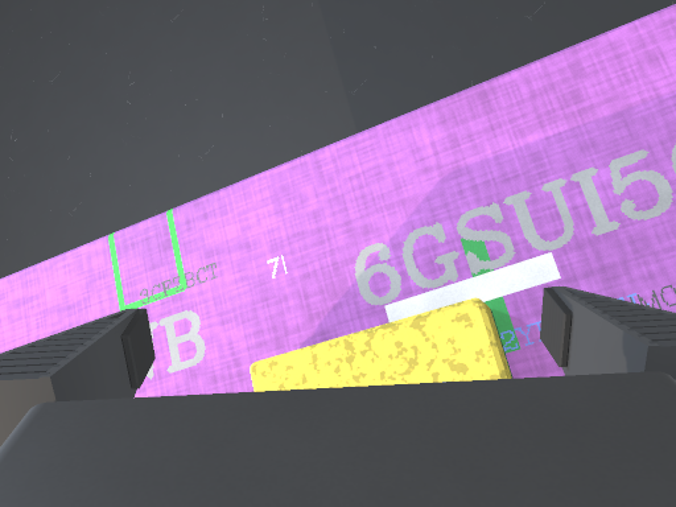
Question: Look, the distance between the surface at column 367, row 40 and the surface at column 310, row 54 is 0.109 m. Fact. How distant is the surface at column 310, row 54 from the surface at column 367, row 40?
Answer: 0.109 m

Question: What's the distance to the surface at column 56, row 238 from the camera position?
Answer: 1.236 m

